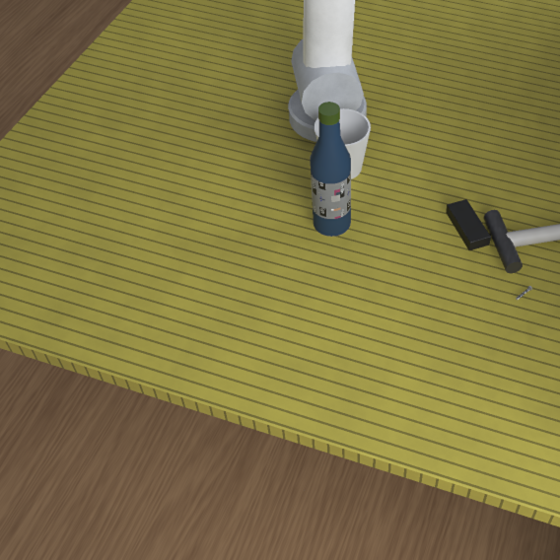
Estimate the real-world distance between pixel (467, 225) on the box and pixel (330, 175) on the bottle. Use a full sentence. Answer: The Euclidean distance from pixel (467, 225) on the box to pixel (330, 175) on the bottle measures 0.8 ft.
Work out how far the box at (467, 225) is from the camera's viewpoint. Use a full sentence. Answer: The depth of the box at (467, 225) is 4.3 ft.
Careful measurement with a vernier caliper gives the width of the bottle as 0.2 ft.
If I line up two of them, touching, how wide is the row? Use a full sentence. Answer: It works out to 0.4 ft.
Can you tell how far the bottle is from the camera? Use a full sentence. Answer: The bottle sits 4.2 ft from the camera.
